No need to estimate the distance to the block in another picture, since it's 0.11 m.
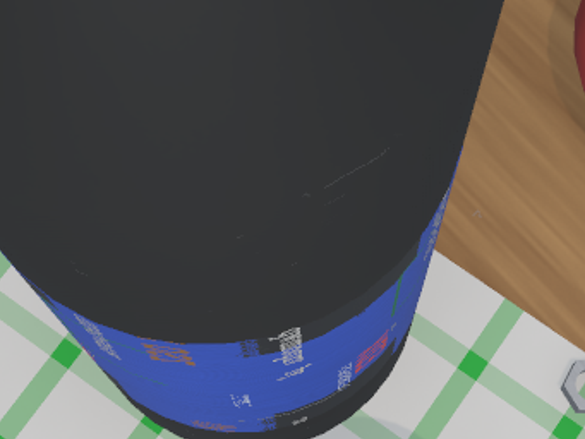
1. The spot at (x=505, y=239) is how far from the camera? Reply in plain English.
About 0.41 m from the camera.
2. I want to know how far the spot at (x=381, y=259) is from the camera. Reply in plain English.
Roughly 0.24 m.
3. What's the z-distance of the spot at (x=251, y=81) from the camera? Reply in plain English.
0.16 m, roughly.
